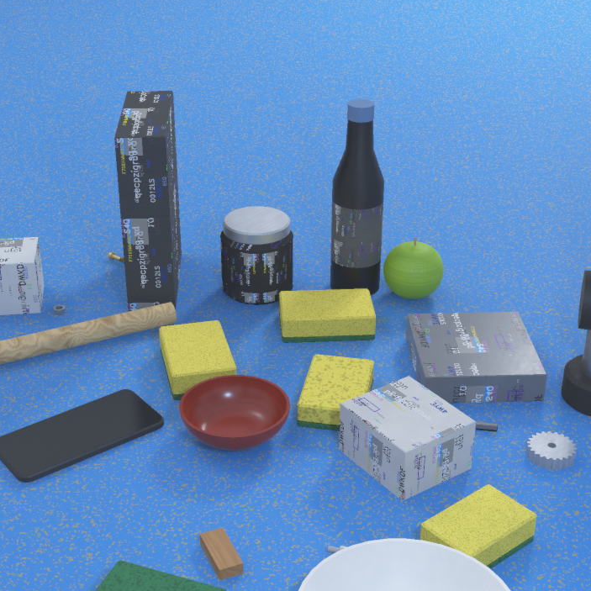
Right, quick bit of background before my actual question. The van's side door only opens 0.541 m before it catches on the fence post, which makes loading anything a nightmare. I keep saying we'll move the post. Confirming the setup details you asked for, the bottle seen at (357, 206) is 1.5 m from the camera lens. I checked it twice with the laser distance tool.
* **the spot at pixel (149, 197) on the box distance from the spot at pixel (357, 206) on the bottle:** 0.277 m
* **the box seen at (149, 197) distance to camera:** 1.443 m
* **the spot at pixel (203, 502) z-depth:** 1.173 m
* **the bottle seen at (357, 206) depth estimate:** 1.5 m
